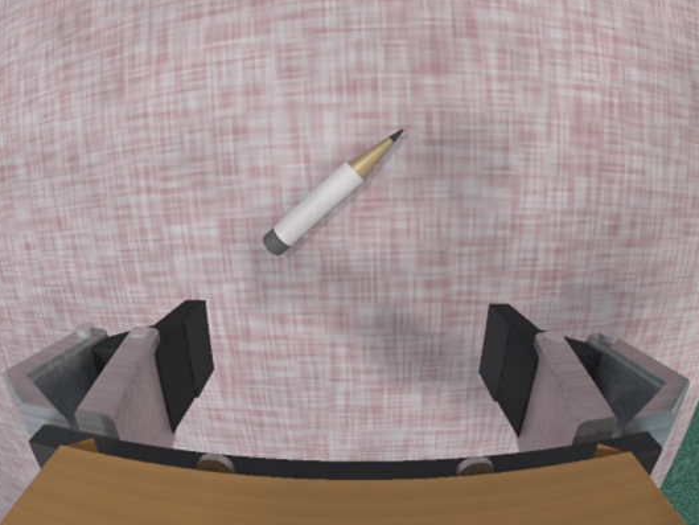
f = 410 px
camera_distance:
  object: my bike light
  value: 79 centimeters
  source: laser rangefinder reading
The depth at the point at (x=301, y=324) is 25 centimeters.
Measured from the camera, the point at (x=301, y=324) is 25 centimeters away.
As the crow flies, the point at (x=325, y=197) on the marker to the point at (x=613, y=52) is 20 centimeters.
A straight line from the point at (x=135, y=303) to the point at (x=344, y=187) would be 16 centimeters long.
